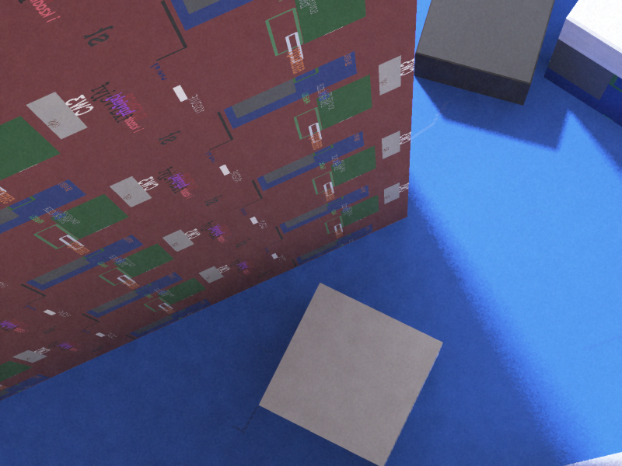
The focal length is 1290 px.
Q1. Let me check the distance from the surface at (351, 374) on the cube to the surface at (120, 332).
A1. approximately 6.9 cm

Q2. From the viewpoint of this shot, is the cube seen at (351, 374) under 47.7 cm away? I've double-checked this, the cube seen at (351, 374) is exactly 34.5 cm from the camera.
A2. yes

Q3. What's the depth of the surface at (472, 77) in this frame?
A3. approximately 38.1 cm

